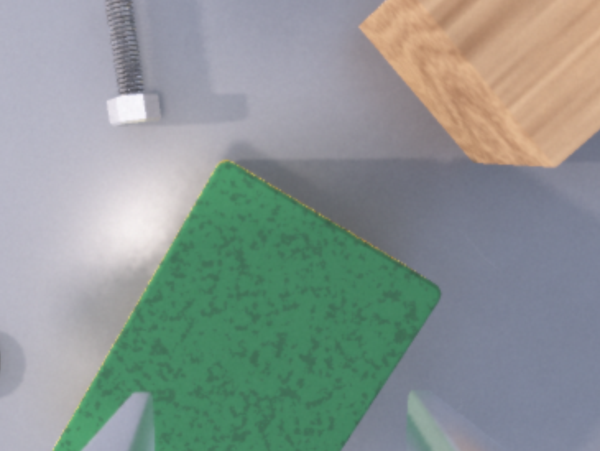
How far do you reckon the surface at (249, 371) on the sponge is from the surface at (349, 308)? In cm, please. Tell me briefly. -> That's roughly 3.1 cm.
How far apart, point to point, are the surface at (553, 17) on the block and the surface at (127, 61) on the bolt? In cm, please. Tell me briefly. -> It's about 10.5 cm.
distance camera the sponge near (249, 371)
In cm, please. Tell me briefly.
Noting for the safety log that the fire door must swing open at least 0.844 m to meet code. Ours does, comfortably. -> Roughly 17.9 cm.
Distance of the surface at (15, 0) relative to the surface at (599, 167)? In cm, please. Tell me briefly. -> Approximately 17.4 cm.
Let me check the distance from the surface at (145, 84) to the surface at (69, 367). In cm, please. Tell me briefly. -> roughly 8.8 cm
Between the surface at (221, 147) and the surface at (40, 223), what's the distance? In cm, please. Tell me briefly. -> Straight line: 5.8 cm.
